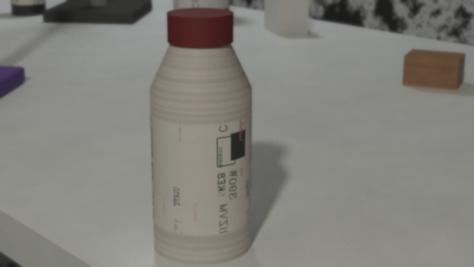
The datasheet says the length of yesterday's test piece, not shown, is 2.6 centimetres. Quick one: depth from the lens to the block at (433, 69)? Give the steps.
True size ≈ 5.2 cm
Edge pixels: (403, 66), (463, 71)
Size in the image = √((463 − 403)² + (71 − 66)²) = 60 px
Focal length ≈ 840 px
Depth = focal length × true size / size in the image = 840 × 5.2 / 60 = 72.8 cm
